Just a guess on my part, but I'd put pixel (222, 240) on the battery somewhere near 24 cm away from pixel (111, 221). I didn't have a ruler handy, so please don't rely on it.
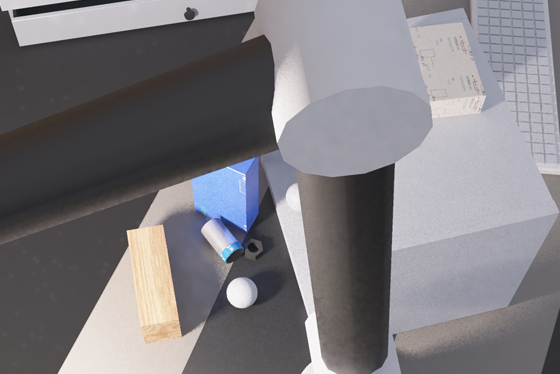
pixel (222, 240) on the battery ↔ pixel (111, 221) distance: 82 cm
